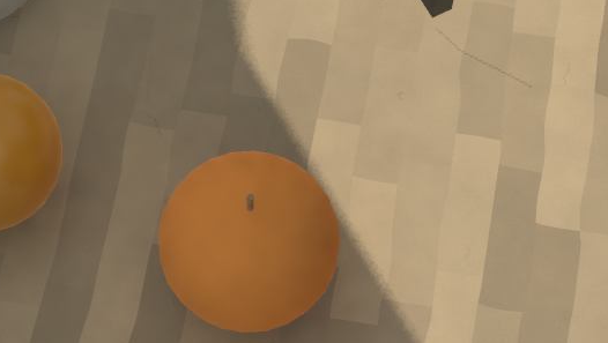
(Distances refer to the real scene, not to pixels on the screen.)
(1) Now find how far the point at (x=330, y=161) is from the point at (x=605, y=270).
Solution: About 12 cm
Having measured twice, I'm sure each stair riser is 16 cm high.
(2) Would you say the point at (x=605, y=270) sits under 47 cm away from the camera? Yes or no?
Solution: No
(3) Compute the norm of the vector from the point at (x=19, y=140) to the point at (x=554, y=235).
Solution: About 22 cm
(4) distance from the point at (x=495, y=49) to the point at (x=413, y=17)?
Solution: About 4 cm
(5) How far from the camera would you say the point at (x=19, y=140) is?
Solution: About 70 cm
